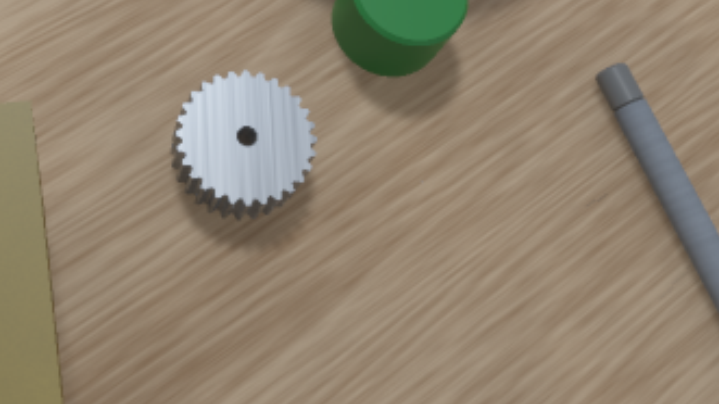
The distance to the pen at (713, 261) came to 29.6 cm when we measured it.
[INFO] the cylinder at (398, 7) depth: 27.2 cm
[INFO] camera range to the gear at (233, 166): 25.4 cm
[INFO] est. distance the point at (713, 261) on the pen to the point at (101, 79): 19.1 cm
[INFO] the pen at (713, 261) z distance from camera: 29.6 cm
